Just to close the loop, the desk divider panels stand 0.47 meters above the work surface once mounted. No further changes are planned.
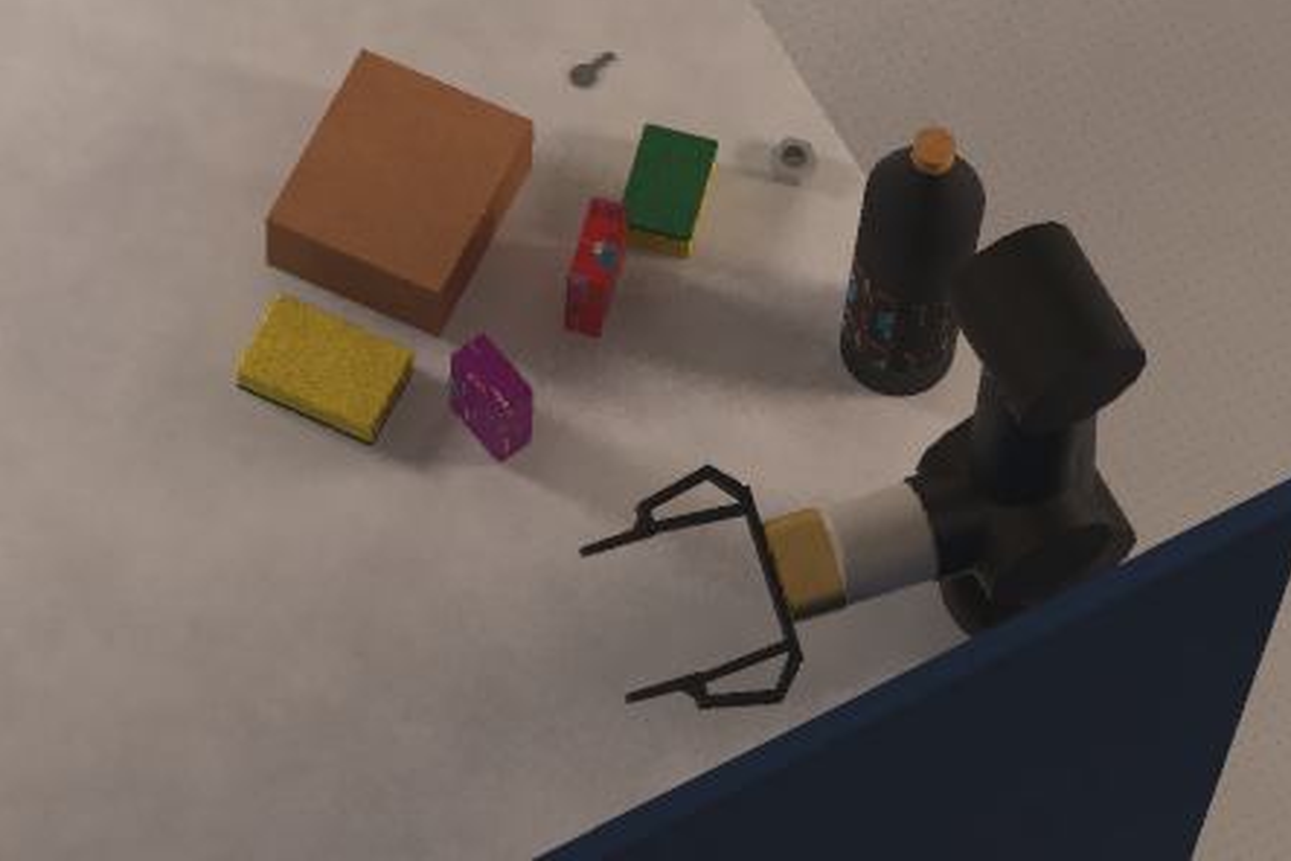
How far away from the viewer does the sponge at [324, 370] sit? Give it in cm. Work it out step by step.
True span ~ 7.9 cm
Edges: (305, 414), (345, 321)
Span in the image = sqrt((345 - 305)**2 + (414 - 321)**2) = 101 px
Focal length ~ 5560 px
Depth = focal length * true span / span in the image = 5560 * 7.9 / 101 = 434.9 cm
